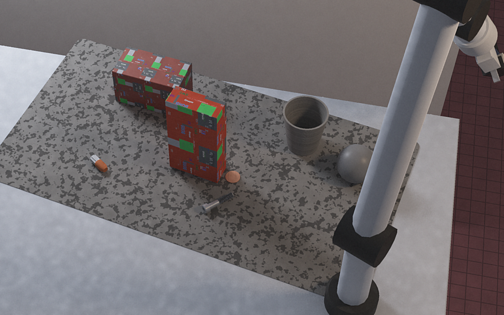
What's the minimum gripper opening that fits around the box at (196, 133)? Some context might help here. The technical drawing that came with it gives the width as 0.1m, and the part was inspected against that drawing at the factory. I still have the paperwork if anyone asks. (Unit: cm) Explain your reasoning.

Real span = 10.0 cm (as stated)
So the width is 10.0 cm.
